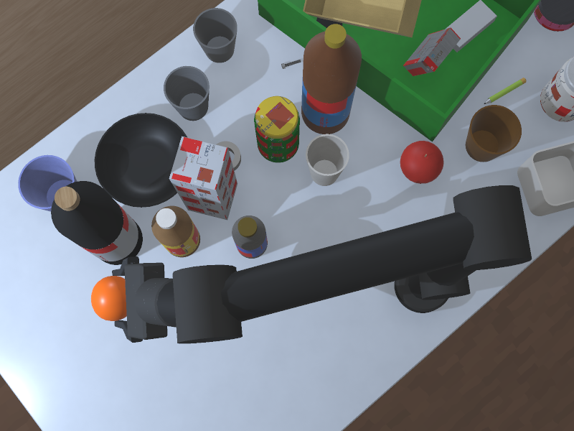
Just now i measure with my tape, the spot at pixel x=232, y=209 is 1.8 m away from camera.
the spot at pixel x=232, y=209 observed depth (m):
1.8
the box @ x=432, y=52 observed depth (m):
1.766
